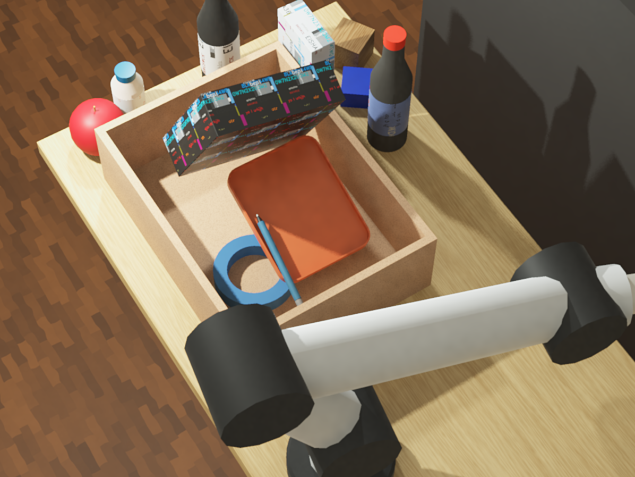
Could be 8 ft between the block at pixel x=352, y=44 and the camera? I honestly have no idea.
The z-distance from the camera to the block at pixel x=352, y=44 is 7 ft.
